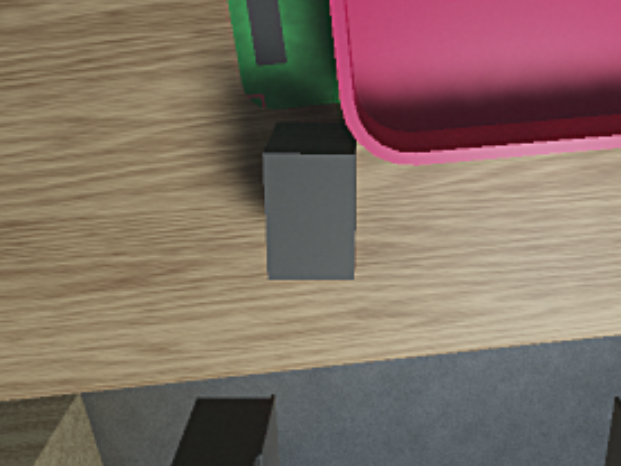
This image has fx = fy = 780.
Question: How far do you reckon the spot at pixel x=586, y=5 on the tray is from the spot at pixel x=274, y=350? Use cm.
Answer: Around 26 centimeters, point to point.

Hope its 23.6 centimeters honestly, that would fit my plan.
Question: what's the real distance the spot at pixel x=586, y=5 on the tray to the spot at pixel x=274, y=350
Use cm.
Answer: I'd say 26 centimeters.

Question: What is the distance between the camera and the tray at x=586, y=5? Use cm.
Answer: It's 38.5 centimeters away.

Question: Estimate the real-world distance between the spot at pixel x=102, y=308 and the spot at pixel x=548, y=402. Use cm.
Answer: ~121.7 centimeters

